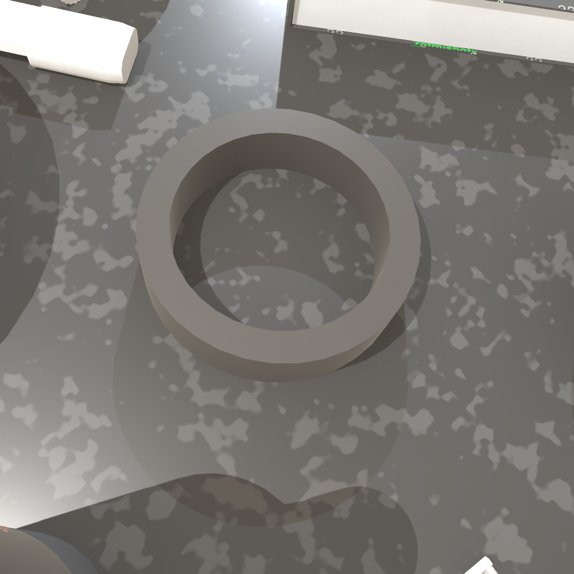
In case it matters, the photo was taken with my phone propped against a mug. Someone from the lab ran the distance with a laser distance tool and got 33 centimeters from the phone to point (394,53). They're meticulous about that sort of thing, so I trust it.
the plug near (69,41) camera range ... 29.2 centimeters
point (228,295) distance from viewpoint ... 27.2 centimeters
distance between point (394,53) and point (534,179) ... 9.3 centimeters
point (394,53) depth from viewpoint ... 33 centimeters
